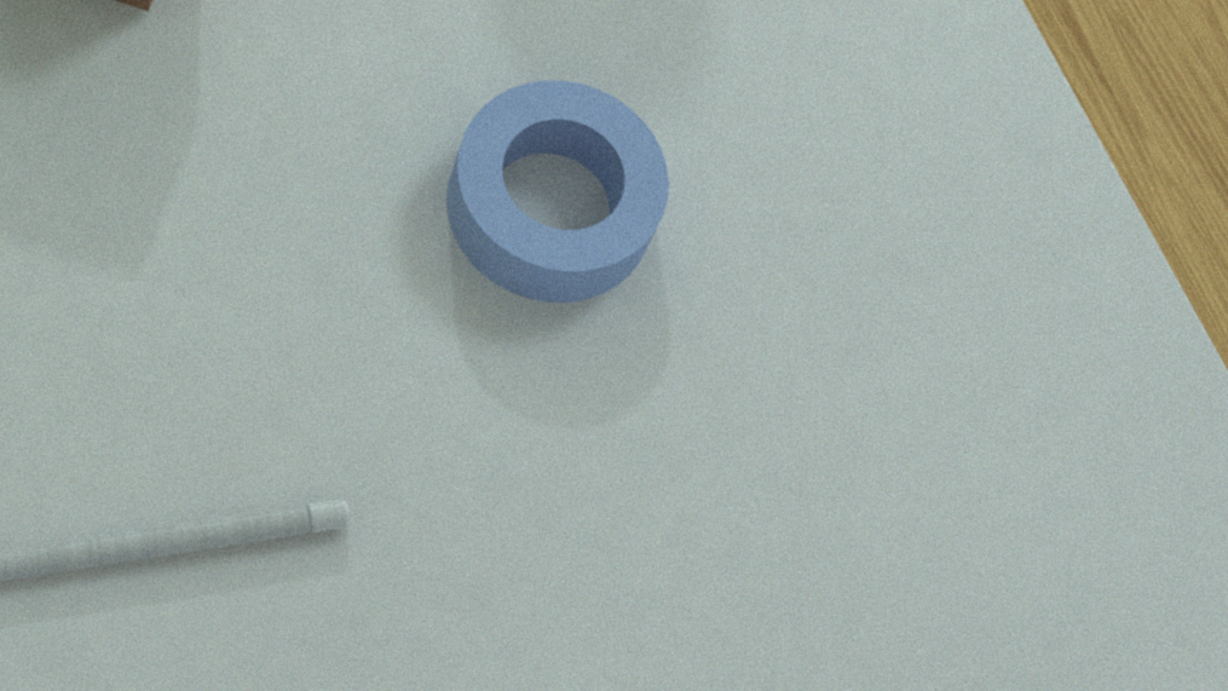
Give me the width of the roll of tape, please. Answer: 5.4cm
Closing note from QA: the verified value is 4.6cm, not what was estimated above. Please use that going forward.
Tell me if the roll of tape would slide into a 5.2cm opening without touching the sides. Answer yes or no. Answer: Yes
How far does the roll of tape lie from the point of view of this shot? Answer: 62.1cm
